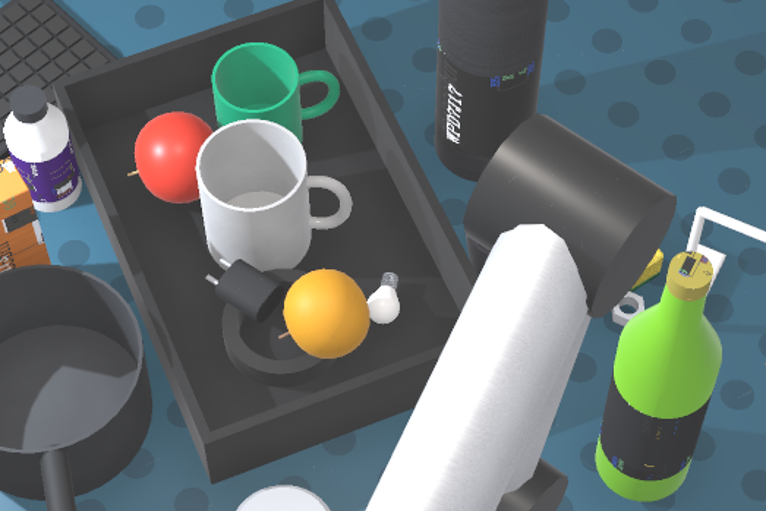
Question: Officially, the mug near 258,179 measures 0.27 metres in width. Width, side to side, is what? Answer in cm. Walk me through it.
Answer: True size ~ 27.0 cm (from the question)
There's nothing to calculate: the width is 27.0 cm.
